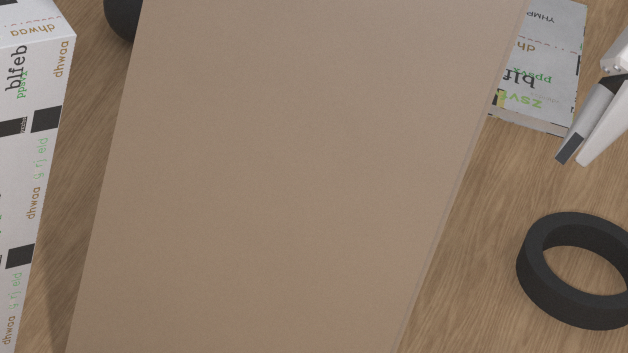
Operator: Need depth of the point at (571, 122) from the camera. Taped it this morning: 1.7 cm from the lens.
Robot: Roughly 1.68 m. The 1.7 cm figure must have the wrong number or unit.
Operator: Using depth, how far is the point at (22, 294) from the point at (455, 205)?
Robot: 0.41 m
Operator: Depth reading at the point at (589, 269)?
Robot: It's about 1.57 m away.
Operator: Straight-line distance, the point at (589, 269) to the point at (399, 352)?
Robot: It comes to 0.2 m.
